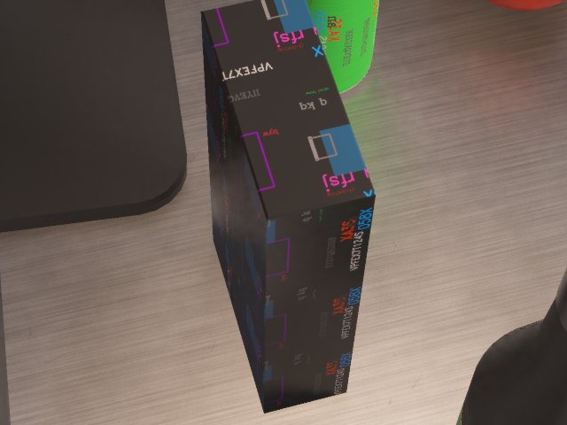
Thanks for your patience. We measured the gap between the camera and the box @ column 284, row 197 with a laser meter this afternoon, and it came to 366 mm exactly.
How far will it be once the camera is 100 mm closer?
266 mm.

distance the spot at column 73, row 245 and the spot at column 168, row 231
Approximately 34 mm.

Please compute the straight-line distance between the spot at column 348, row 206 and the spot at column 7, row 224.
Approximately 179 mm.

